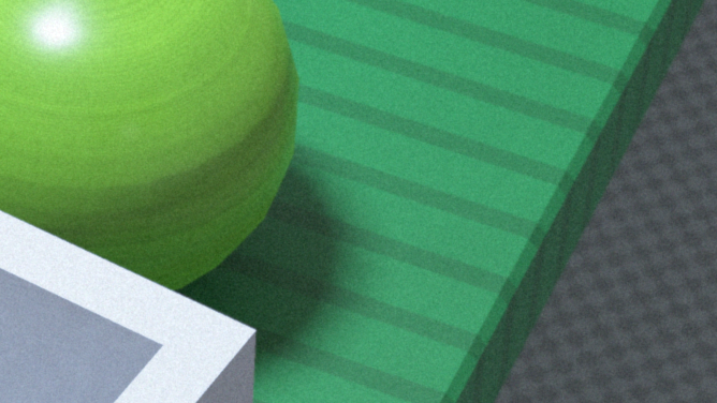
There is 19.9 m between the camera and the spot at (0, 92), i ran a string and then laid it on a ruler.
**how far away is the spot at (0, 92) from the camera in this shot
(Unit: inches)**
It looks closer to 19.9 in, so I'd double-check that 19.9 m.

